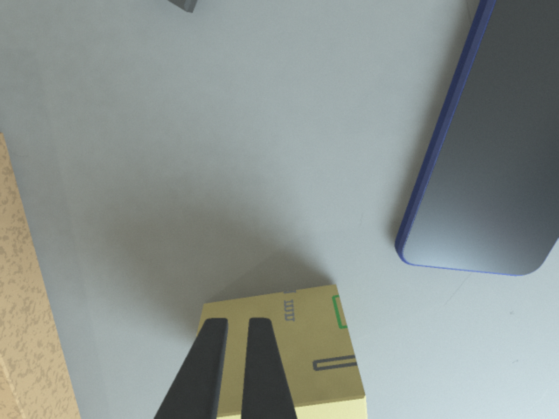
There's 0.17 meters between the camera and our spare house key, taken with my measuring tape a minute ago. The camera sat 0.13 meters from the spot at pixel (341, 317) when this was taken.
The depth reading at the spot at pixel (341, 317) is 0.13 meters.
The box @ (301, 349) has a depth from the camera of 0.12 meters.
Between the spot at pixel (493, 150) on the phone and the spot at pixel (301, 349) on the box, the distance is 0.092 meters.
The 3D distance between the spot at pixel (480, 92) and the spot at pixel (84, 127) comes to 0.125 meters.
